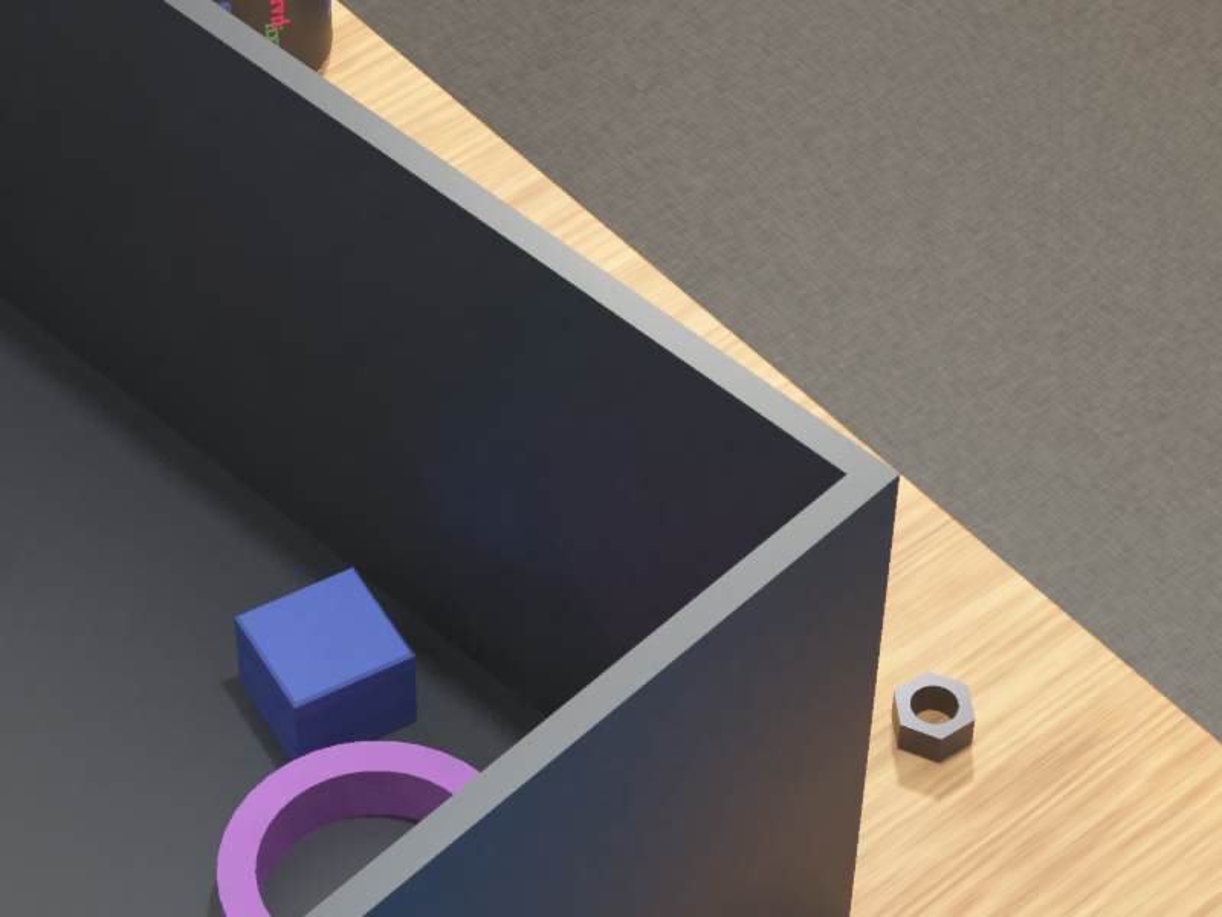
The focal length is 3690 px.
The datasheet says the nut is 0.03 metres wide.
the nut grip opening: 0.03 metres
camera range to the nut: 1.39 metres
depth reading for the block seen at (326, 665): 1.35 metres
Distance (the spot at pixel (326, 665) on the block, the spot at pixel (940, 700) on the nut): 0.23 metres
